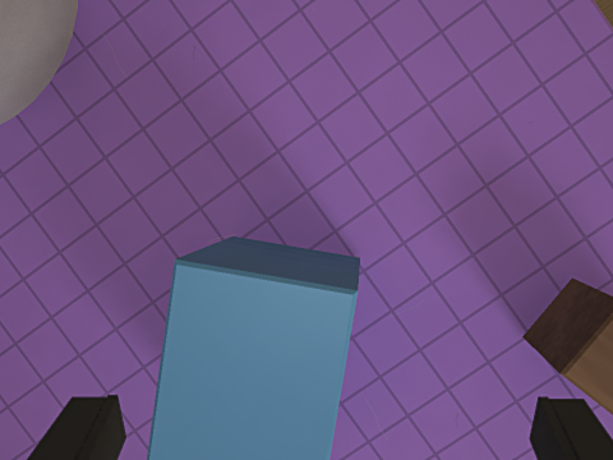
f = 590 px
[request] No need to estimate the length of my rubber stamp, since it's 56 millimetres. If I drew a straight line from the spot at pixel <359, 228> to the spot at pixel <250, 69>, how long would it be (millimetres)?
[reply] ~73 millimetres
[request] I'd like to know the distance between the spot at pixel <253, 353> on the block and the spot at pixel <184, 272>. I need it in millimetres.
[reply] ~28 millimetres
